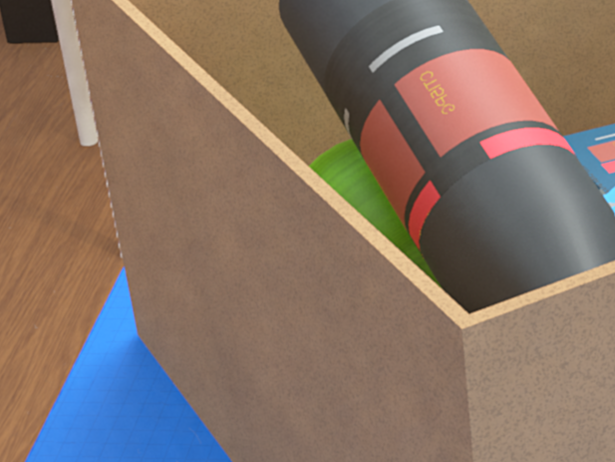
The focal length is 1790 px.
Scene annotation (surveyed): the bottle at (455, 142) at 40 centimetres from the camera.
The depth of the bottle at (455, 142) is 40 centimetres.
